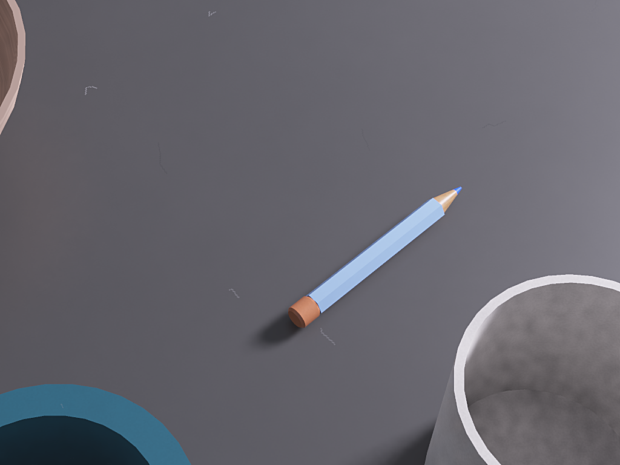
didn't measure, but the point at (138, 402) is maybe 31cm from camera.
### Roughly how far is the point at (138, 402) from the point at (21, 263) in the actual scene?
8.1cm

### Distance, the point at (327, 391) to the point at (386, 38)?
18.9cm

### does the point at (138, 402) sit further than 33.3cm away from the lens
yes

